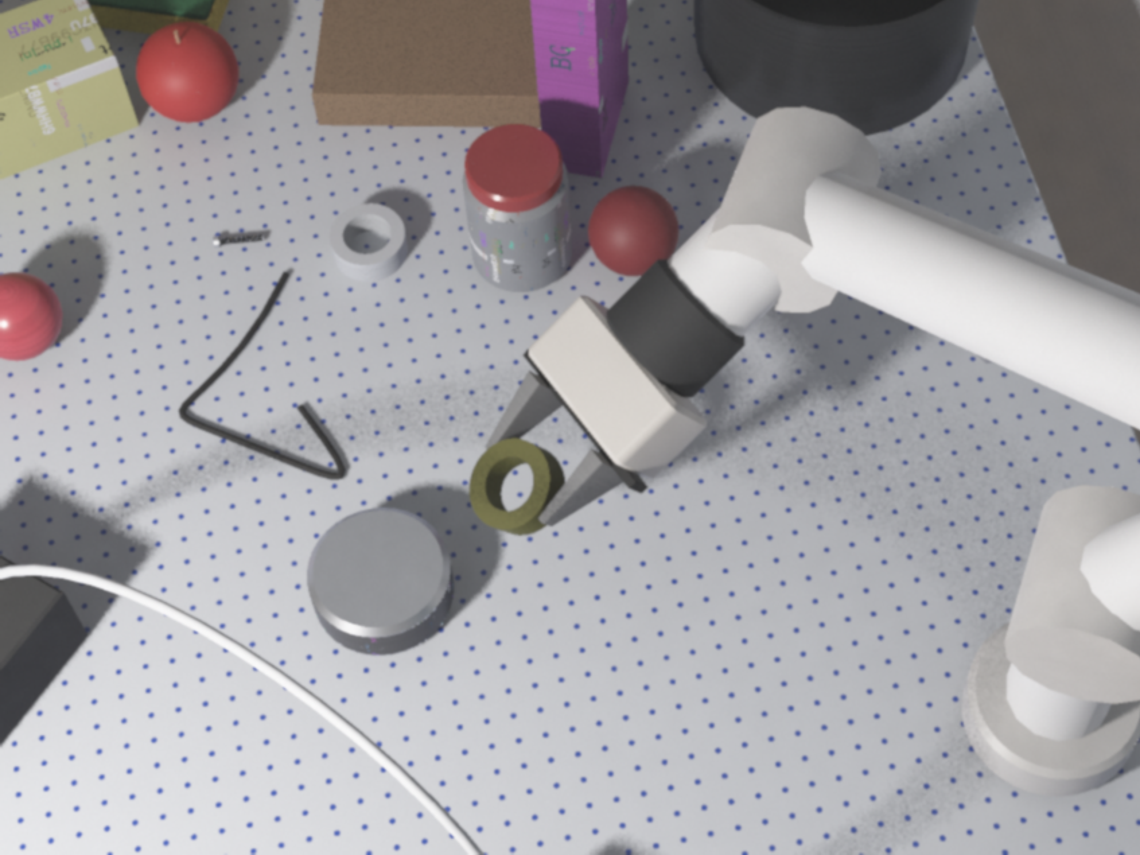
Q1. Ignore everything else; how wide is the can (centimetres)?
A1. 8

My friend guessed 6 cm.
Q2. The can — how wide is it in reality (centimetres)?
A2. 8

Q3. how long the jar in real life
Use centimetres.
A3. 11

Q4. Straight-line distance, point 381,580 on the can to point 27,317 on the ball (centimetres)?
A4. 29

